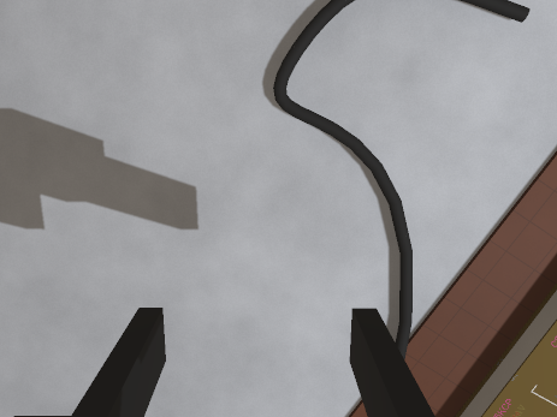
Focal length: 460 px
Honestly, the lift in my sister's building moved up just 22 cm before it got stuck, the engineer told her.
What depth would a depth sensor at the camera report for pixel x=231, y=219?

26 cm

